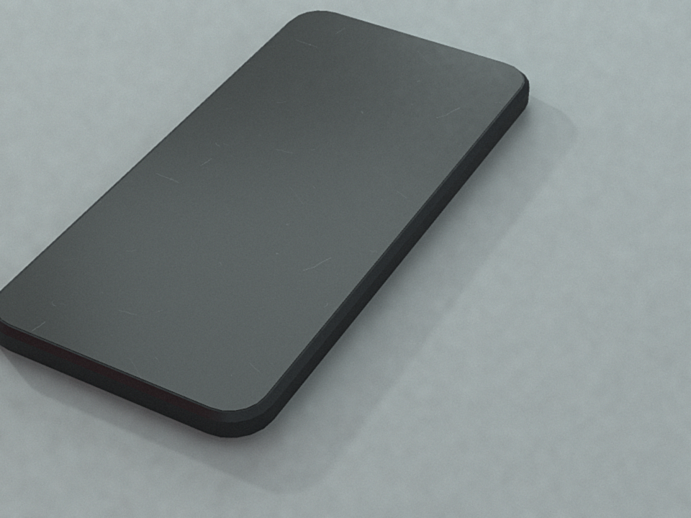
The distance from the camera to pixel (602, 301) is 16 inches.
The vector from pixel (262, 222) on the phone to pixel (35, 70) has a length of 4 inches.
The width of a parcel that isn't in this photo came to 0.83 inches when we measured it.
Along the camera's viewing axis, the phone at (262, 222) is 16 inches out.
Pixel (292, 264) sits 16 inches from the camera.
